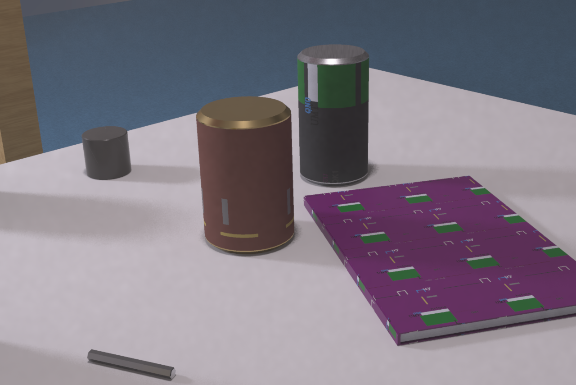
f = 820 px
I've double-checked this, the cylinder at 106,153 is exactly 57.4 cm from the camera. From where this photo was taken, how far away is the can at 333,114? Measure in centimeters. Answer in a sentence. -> The z-distance from the camera to the can at 333,114 is 53.6 cm.
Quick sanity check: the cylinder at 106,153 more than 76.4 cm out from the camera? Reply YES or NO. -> NO
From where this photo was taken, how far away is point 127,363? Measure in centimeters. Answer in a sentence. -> Measured from the camera, point 127,363 is 36.5 cm away.
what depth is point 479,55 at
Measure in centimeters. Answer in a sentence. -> The depth of point 479,55 is 276.2 cm.
